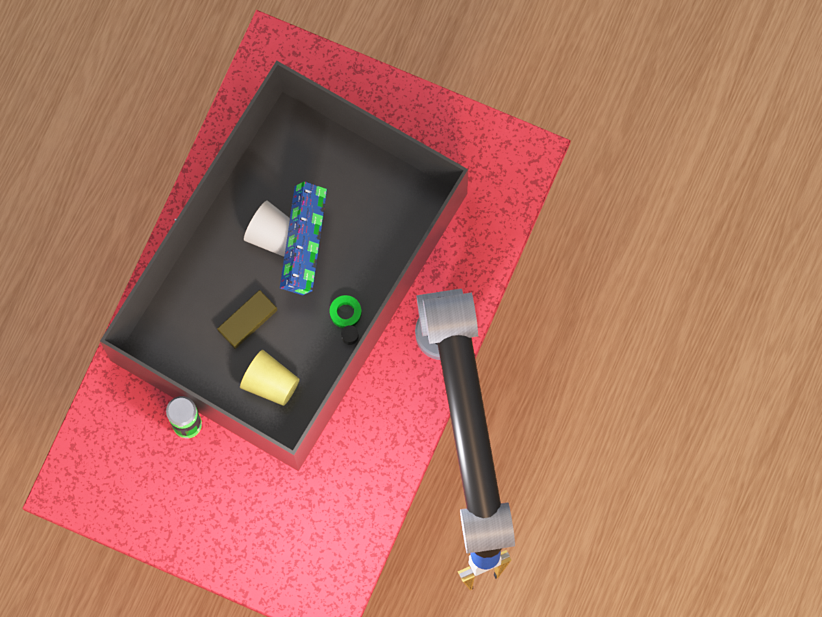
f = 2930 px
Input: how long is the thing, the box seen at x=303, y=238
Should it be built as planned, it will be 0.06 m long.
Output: About 0.2 m
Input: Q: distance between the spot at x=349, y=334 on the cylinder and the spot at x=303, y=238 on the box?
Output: About 0.2 m
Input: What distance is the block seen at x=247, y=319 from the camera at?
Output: About 5.3 m
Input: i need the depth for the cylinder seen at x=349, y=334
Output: About 5.3 m
